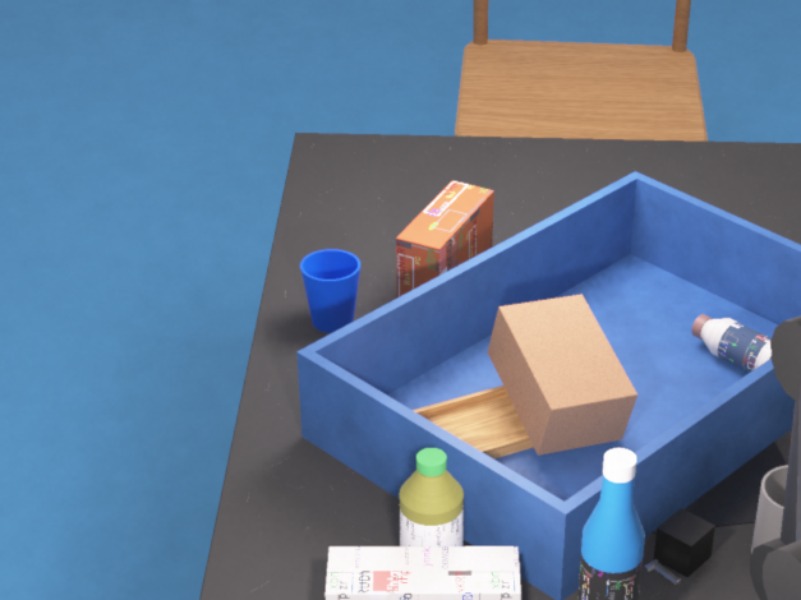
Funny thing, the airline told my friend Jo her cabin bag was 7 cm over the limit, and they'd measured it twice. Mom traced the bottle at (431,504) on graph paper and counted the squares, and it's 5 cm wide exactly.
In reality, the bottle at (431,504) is 5 cm wide.
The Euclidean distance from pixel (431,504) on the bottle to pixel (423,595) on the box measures 7 cm.
